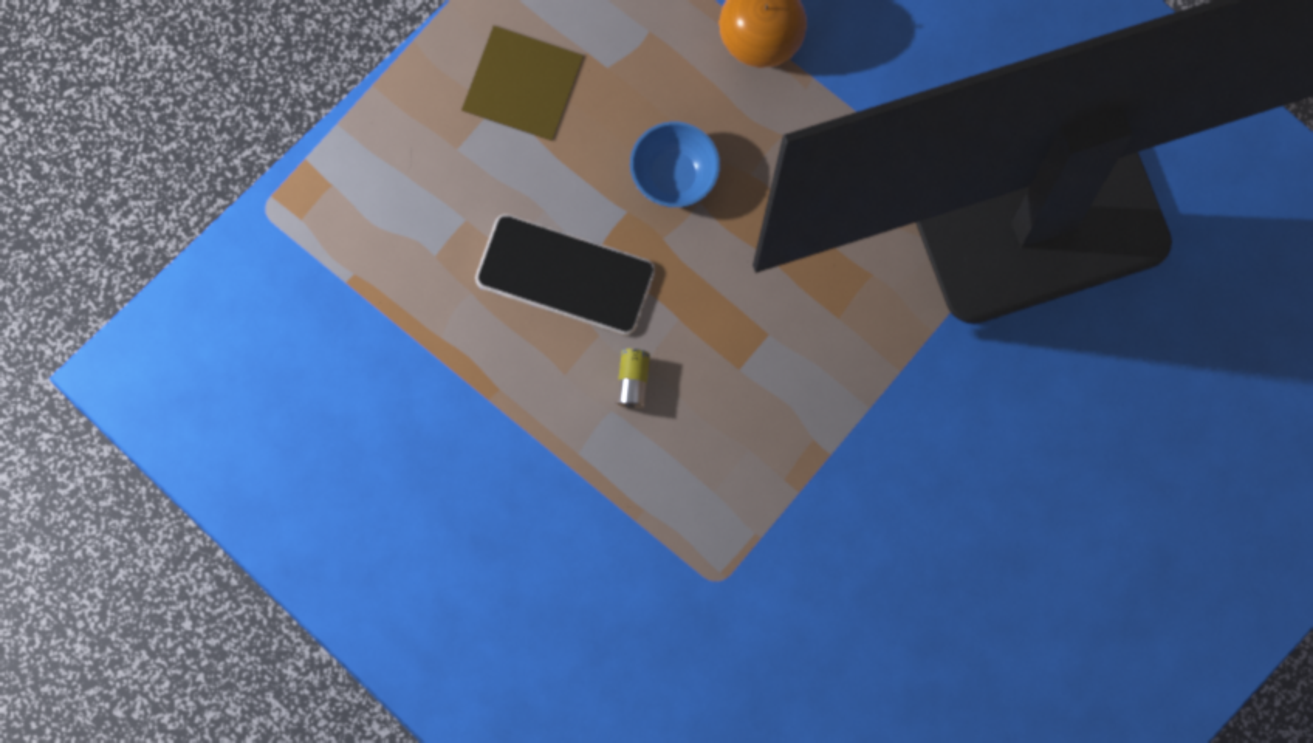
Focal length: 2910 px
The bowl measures 0.08 m across.
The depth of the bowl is 2.69 m.
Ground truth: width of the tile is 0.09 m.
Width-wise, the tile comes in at 0.09 m.
